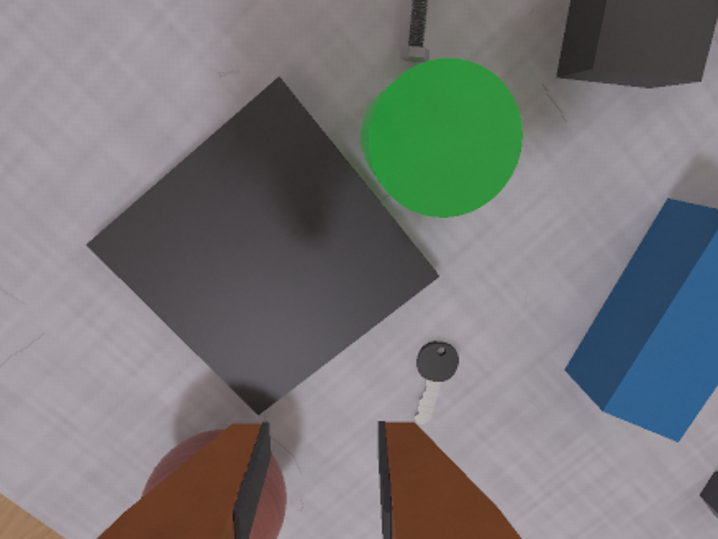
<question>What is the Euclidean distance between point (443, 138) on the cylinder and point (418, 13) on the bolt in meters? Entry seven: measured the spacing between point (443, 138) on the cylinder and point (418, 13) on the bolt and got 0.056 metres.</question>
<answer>0.056 metres.</answer>
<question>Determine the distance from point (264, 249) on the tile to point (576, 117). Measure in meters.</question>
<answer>Roughly 0.114 metres.</answer>
